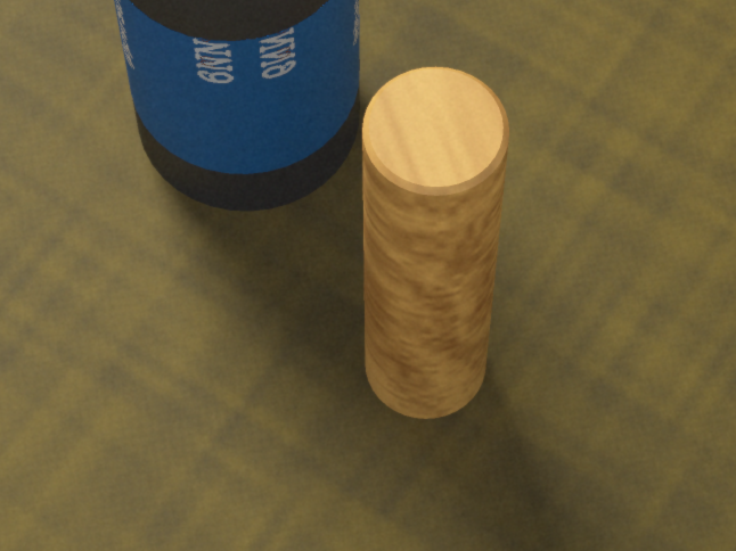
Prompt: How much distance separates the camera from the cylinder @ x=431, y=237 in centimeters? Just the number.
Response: 36.6

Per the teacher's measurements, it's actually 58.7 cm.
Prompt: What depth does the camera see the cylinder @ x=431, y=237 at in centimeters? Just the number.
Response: 58.7

